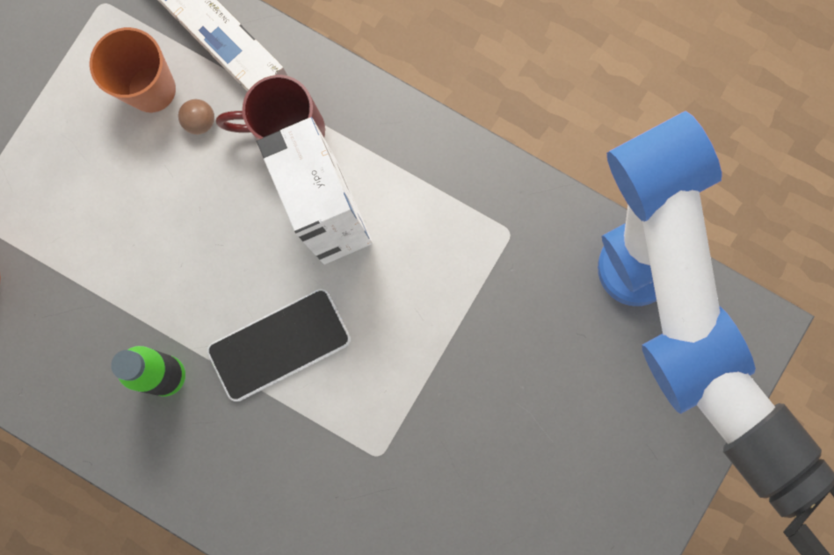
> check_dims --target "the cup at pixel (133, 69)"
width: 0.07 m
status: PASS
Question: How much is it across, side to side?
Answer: 0.07 m

